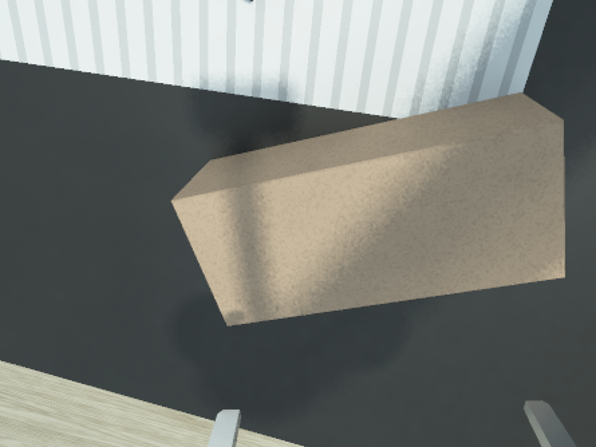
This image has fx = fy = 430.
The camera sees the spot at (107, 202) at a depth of 0.274 metres.
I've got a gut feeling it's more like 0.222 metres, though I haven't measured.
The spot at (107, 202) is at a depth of 0.274 metres.
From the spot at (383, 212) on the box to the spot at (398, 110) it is 0.064 metres.
